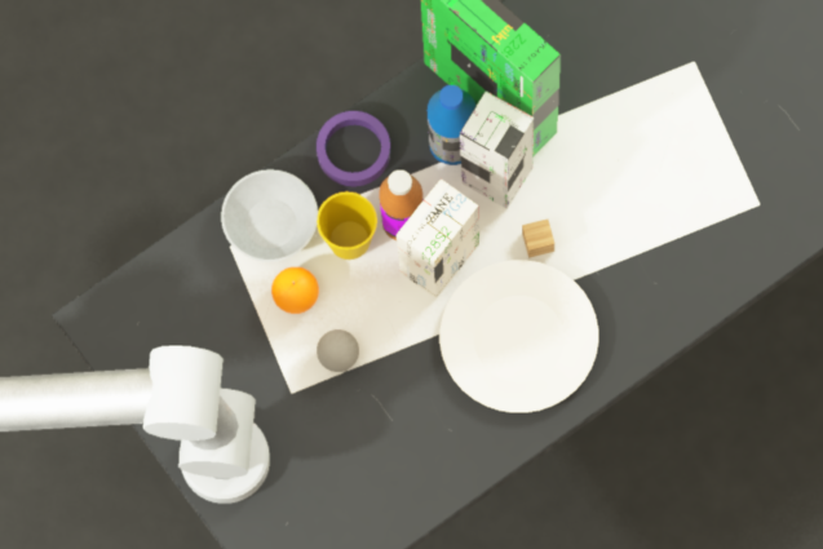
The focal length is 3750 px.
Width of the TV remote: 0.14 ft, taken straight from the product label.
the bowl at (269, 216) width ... 0.4 ft
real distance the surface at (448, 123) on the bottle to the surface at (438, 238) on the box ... 0.5 ft
